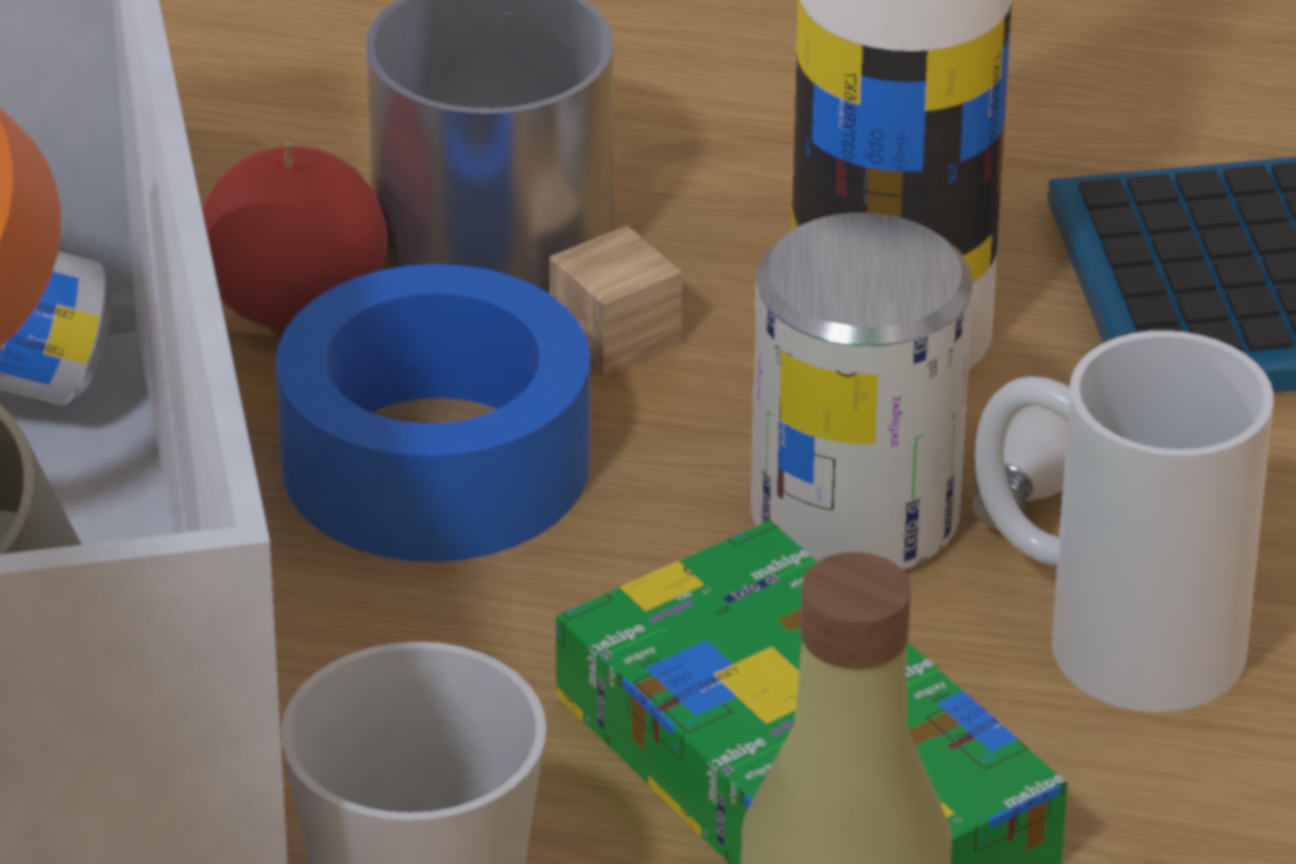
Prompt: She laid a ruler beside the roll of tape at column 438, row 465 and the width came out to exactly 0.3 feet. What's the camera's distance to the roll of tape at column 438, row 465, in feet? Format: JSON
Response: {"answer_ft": 4.6}

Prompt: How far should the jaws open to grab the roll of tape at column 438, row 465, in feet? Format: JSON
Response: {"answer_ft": 0.3}

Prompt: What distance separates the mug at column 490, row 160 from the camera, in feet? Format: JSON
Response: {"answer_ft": 4.8}

